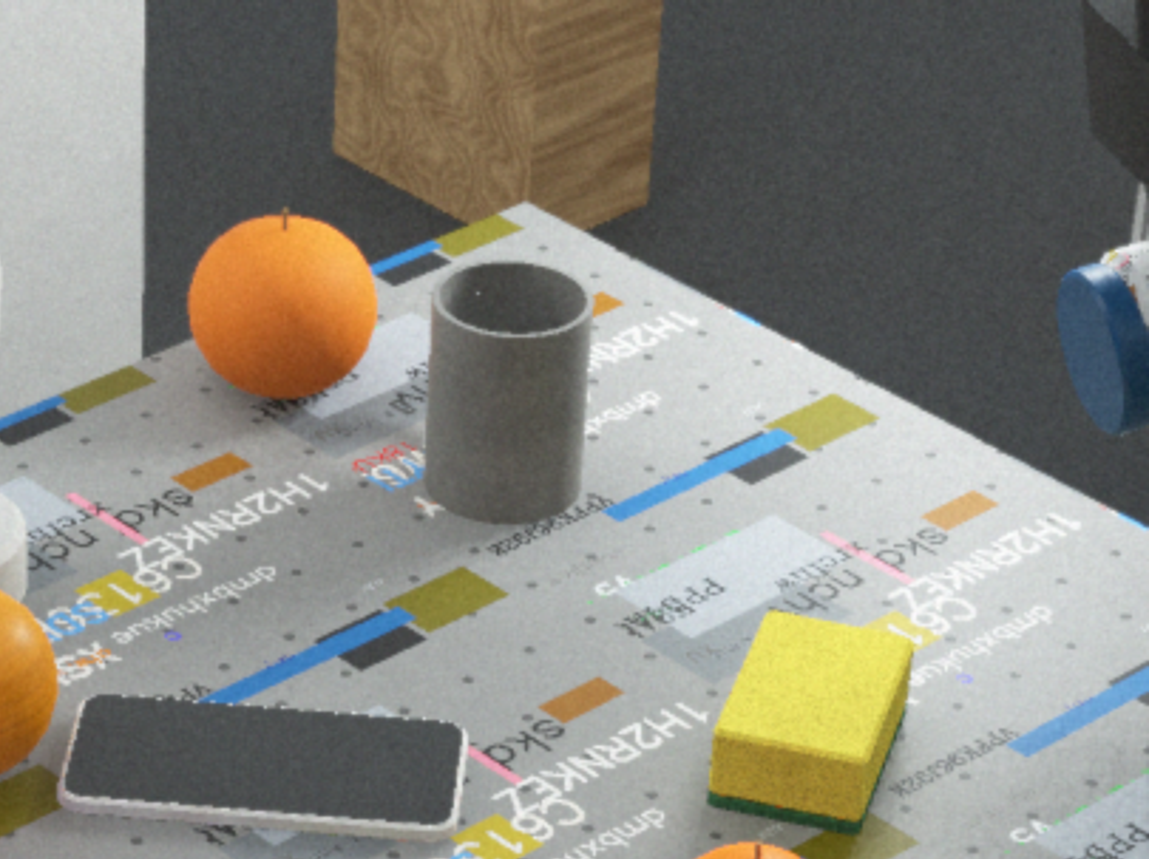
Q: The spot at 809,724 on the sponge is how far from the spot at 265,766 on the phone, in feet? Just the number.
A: 0.7
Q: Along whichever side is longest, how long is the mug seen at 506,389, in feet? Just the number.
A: 0.4
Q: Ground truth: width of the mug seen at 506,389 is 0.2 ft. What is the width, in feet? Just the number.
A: 0.2
